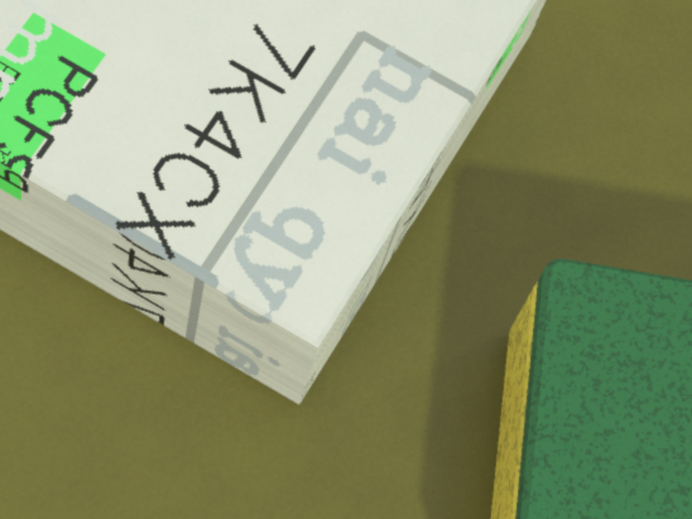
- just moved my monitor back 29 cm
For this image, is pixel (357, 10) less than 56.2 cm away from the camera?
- Yes.
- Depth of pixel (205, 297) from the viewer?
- About 31.3 cm from the camera.
